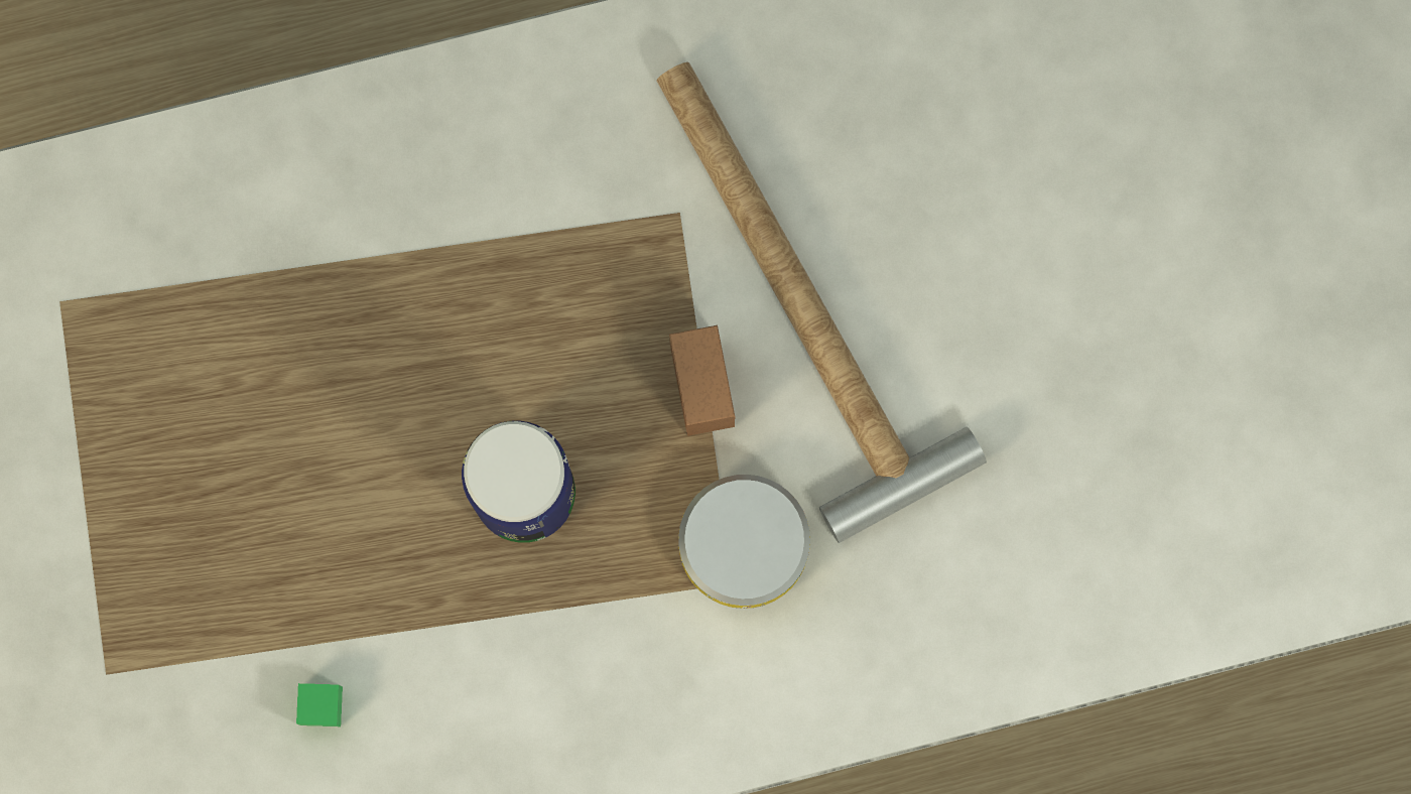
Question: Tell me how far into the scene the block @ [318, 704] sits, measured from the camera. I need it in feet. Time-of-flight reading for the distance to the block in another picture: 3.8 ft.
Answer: 7.7

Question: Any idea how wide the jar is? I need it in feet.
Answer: 0.2

